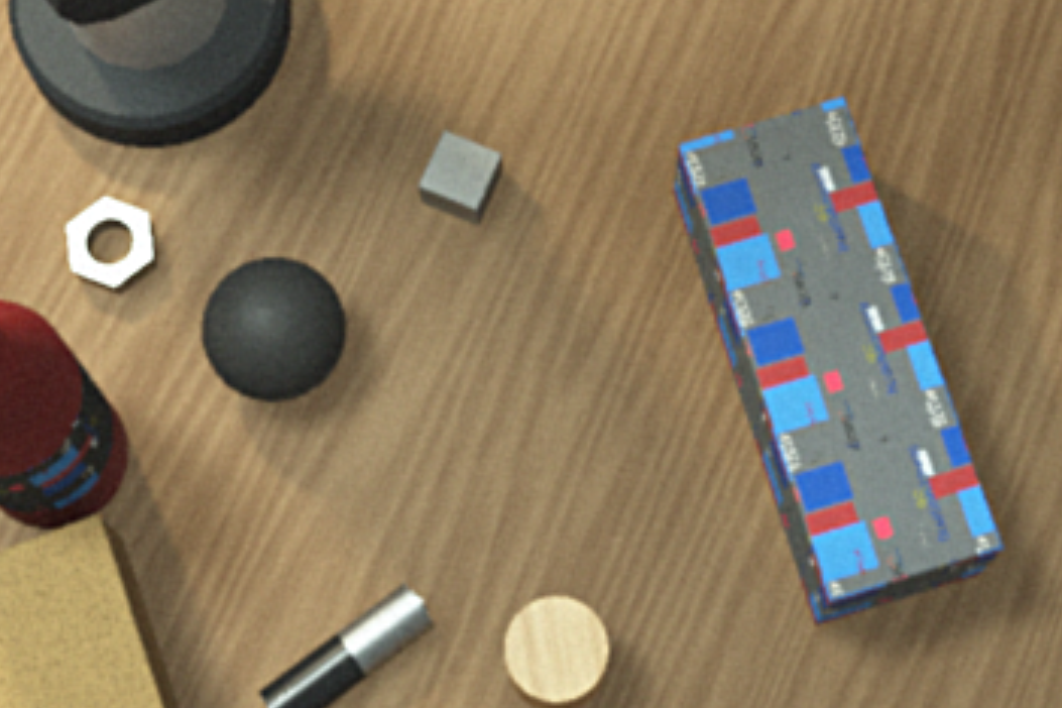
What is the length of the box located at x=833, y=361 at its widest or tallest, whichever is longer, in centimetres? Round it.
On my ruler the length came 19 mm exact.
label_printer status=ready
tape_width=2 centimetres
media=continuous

It looks closer to 19 centimetres, so I'd double-check that 19 mm.

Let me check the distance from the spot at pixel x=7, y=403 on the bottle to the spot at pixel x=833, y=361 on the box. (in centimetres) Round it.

About 31 centimetres, straight-line.

